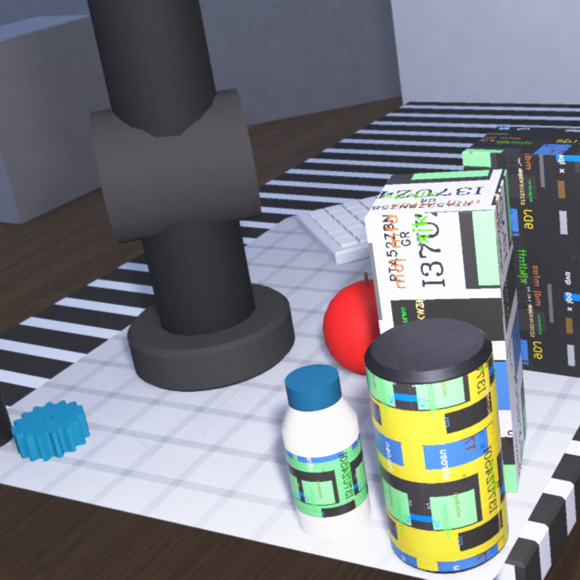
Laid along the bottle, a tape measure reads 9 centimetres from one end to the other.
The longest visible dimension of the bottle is 9 centimetres.
